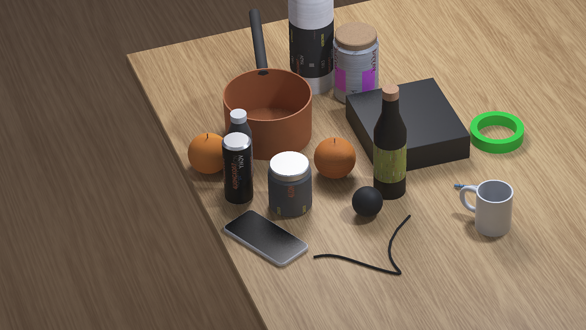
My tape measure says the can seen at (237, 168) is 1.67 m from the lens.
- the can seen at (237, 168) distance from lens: 1.67 m
